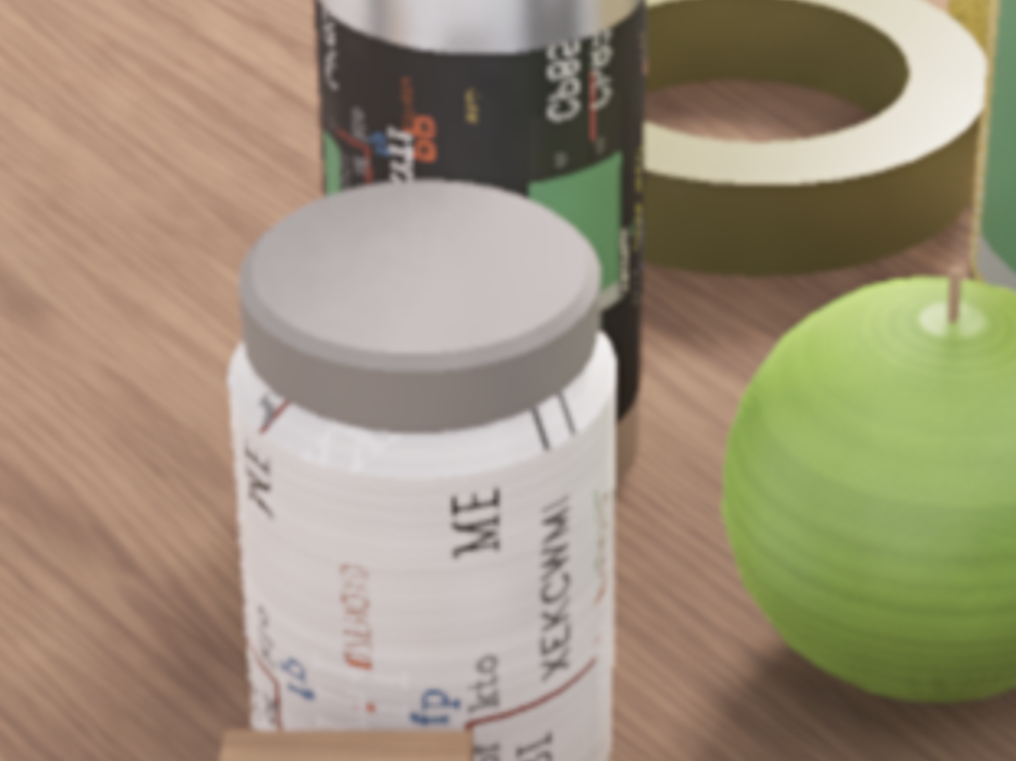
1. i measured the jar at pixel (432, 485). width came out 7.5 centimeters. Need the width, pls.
7.5 centimeters
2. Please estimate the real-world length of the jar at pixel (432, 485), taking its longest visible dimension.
~11.2 centimeters
